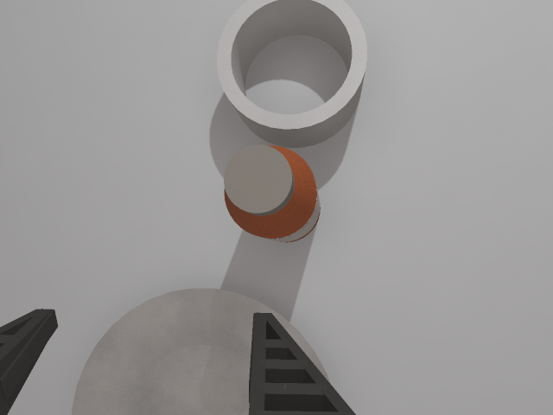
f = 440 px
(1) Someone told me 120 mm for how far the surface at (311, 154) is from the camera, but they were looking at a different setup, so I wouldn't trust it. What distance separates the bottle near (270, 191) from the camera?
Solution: 190 mm
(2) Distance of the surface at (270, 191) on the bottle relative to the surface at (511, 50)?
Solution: 227 mm
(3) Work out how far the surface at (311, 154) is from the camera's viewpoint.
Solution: 316 mm
